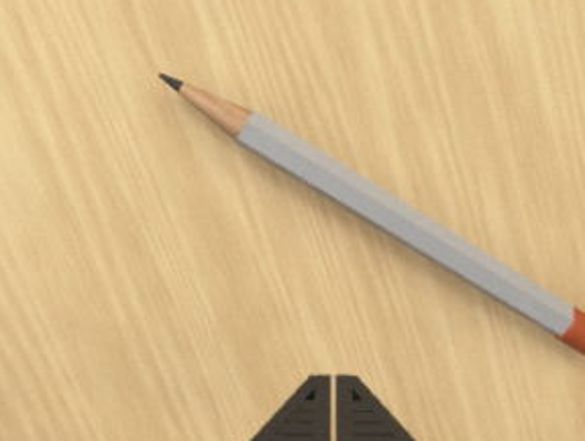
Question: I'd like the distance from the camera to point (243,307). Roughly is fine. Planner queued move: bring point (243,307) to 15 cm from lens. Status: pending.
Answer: 22 cm

